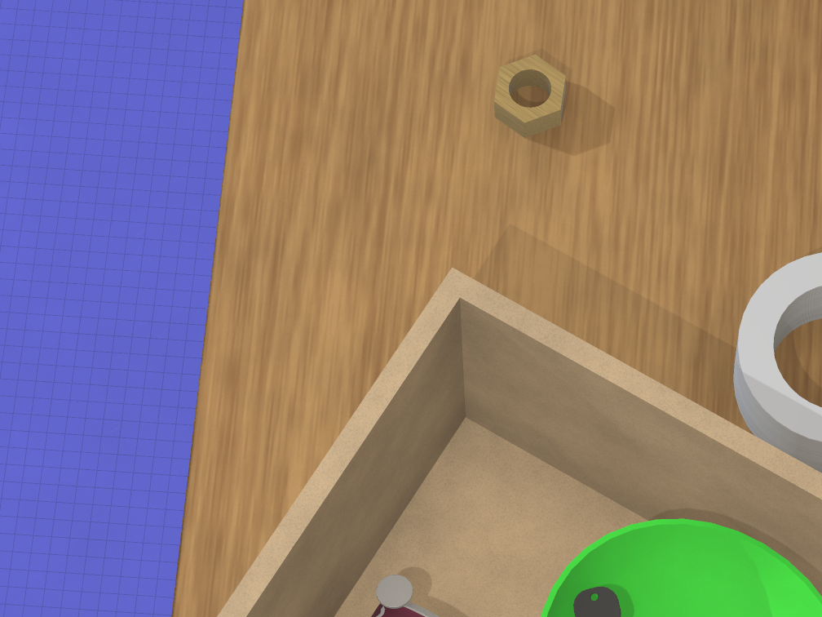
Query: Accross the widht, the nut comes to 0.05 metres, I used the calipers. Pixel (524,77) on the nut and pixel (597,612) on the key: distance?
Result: 0.49 metres
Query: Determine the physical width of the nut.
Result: 0.05 metres
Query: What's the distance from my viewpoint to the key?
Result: 2.31 metres
